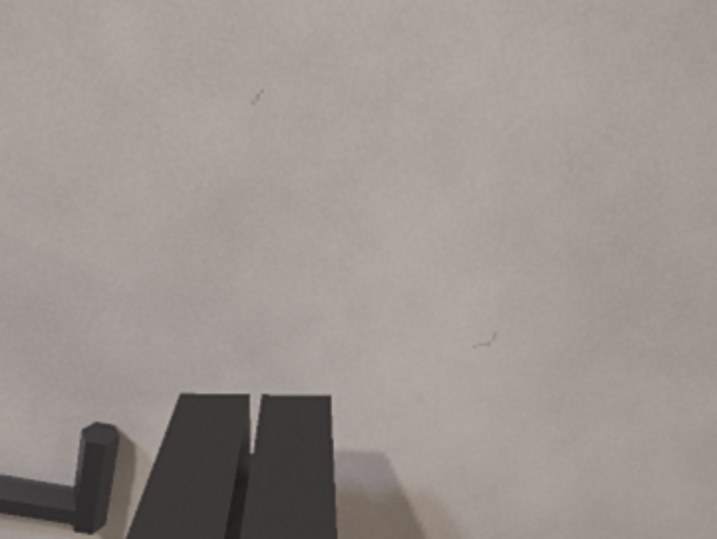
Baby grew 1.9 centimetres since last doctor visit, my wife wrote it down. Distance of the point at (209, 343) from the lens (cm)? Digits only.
12.6
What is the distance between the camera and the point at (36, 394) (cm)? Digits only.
12.6
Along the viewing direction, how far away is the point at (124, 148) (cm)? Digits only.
11
